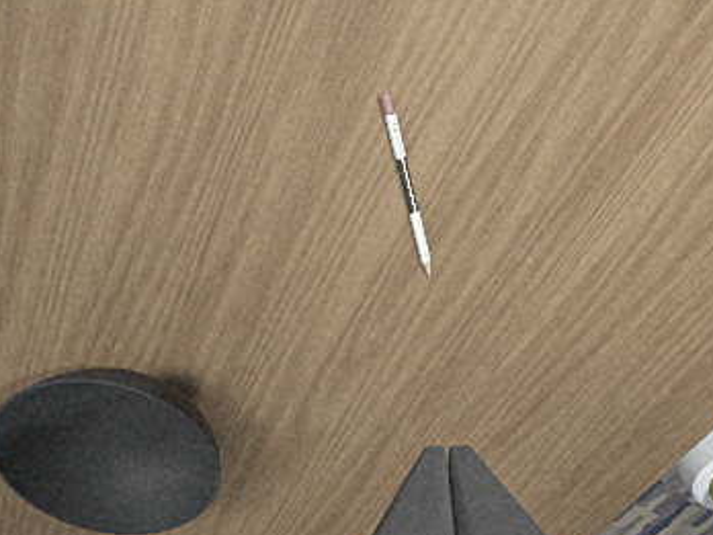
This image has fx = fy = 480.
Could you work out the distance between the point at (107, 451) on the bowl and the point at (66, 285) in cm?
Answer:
16.5 centimeters.
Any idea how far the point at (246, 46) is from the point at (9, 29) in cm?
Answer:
13.7 centimeters.
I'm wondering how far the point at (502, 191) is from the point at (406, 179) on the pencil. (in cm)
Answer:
7 centimeters.
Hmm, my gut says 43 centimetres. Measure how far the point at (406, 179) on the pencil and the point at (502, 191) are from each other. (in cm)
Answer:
7 centimeters.
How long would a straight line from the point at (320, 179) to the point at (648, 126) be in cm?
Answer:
22.6 centimeters.
